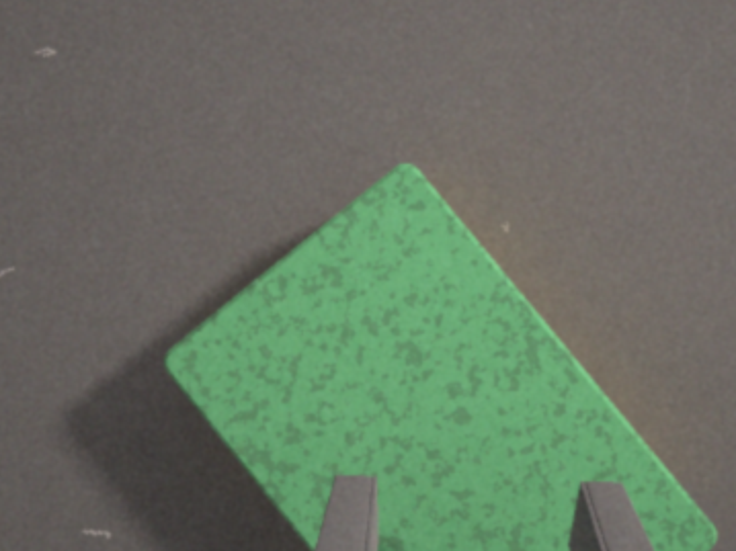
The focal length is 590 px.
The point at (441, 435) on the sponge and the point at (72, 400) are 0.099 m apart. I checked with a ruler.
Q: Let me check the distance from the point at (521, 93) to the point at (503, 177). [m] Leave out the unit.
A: 0.024
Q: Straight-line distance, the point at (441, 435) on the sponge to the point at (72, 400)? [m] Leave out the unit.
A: 0.099
